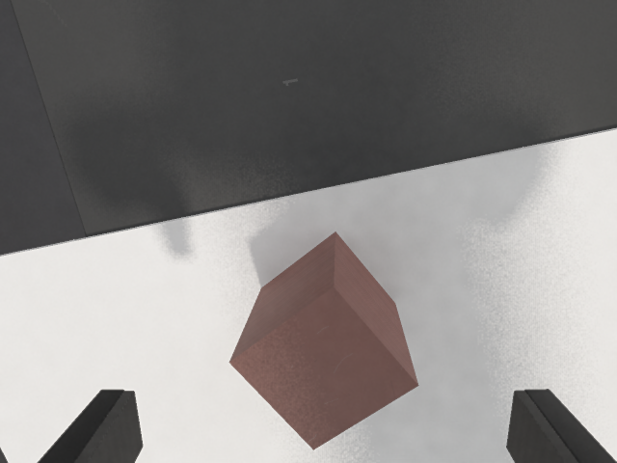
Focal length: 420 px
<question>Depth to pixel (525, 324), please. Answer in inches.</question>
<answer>5.7 inches.</answer>
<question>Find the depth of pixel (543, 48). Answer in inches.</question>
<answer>4.9 inches.</answer>
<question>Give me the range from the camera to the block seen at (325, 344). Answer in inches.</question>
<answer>4 inches.</answer>
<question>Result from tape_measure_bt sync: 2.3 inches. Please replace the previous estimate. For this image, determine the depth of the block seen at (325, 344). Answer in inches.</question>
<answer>2.3 inches.</answer>
